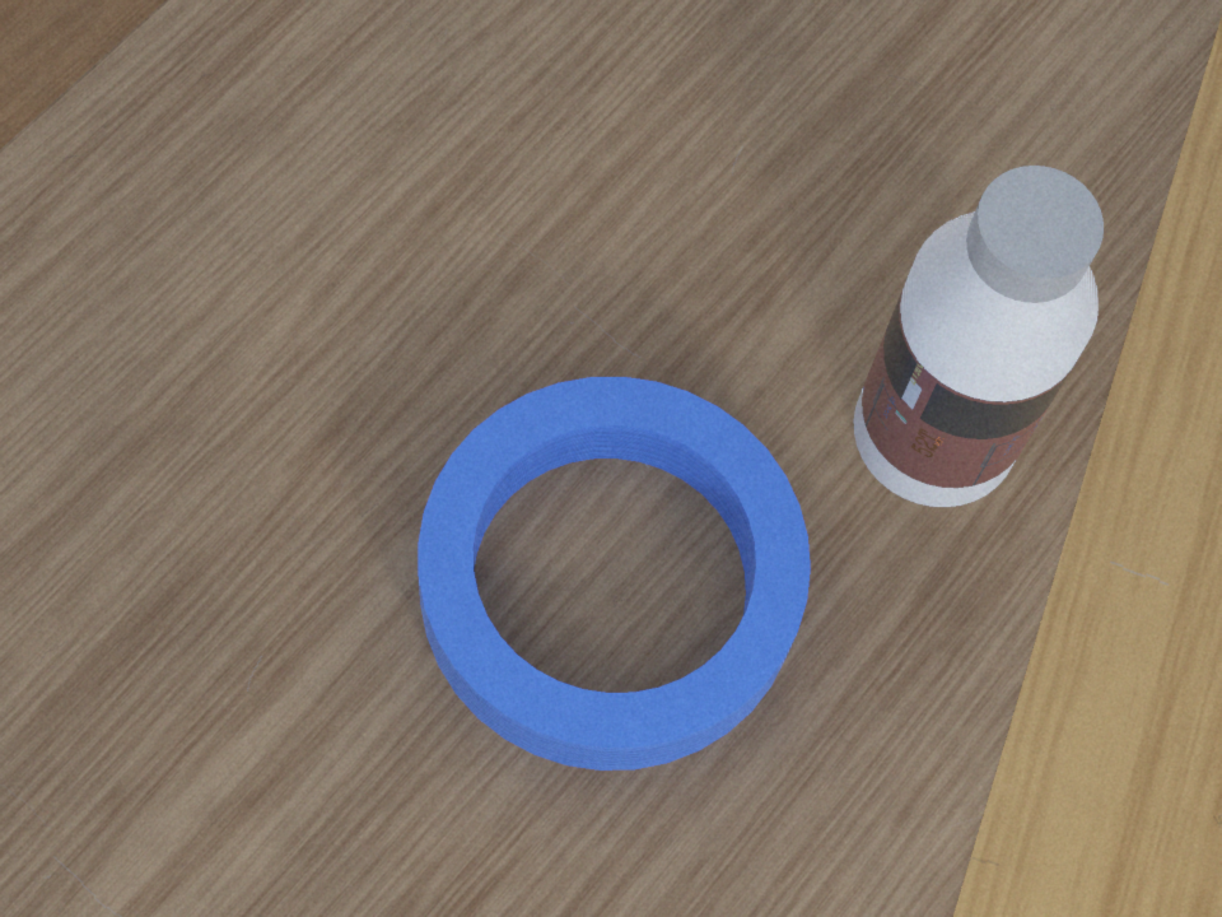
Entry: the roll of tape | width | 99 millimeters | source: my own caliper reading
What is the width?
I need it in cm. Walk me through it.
Actual size = 9.9 cm (as stated)
No estimate is needed, so the answer is 9.9 cm.
